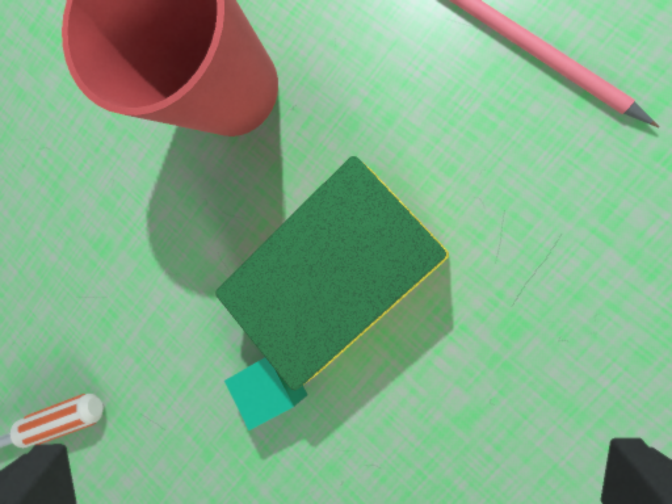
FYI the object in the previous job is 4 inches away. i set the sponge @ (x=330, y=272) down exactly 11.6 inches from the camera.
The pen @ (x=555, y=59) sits 11.8 inches from the camera.
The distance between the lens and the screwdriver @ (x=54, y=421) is 14.9 inches.
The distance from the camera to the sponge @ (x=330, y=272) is 11.6 inches.
